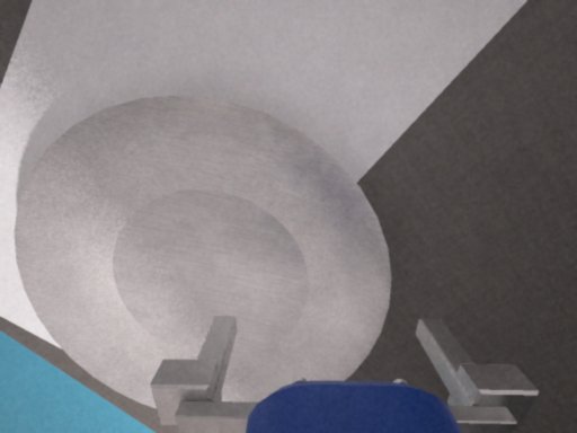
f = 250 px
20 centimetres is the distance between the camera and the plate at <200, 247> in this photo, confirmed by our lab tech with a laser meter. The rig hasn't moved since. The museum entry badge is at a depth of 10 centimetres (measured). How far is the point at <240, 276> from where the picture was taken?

20.8 centimetres

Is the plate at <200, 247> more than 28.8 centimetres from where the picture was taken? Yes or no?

No

